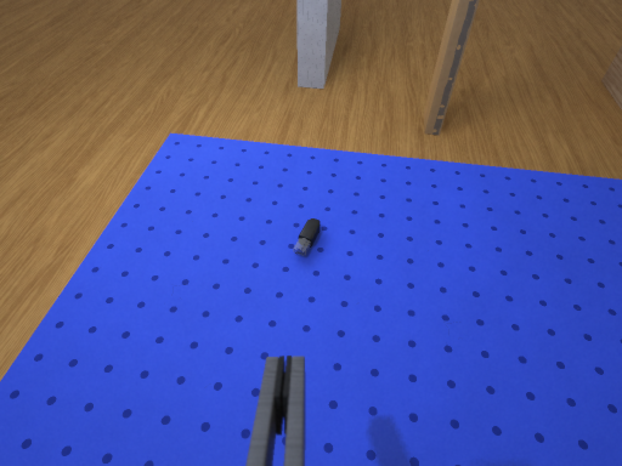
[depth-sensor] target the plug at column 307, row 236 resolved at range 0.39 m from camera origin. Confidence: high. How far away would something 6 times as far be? 2.34 m
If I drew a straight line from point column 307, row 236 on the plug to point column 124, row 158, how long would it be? 1.406 m
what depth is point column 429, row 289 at 0.367 m
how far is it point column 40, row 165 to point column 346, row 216 1.544 m
